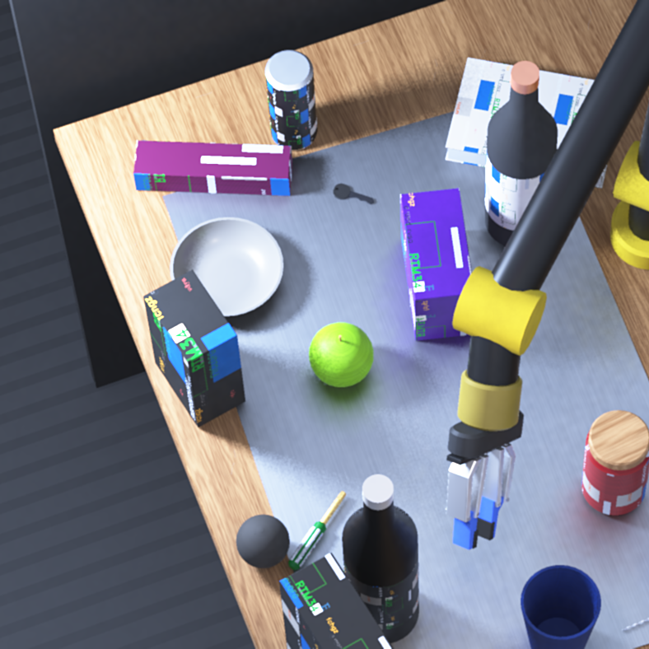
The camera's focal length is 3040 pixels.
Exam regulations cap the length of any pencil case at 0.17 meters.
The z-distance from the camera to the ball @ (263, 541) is 3.17 meters.
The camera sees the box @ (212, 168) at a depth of 3.41 meters.
